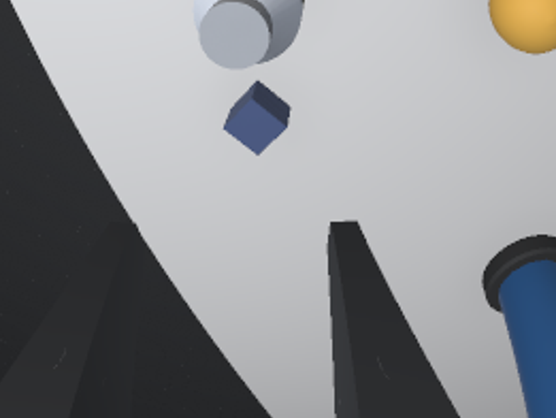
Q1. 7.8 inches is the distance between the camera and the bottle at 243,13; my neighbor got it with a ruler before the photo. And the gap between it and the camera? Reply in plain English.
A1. The range from the camera to the bottle at 243,13 is 7.8 inches.

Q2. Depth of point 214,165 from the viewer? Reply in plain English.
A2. Measured from the camera, point 214,165 is 15.9 inches away.

